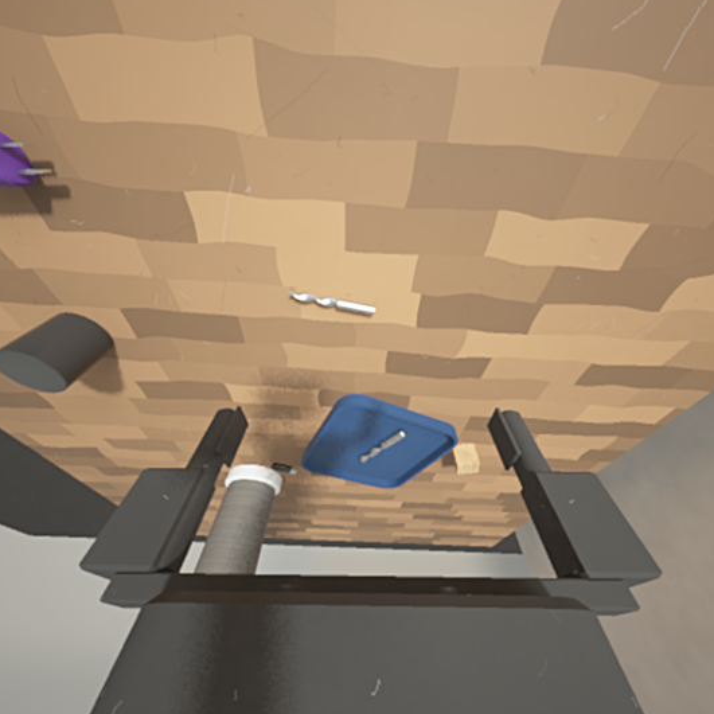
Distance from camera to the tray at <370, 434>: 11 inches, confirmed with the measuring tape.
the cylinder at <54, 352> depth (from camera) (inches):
7
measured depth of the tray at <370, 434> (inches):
11
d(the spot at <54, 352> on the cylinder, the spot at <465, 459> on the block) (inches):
14
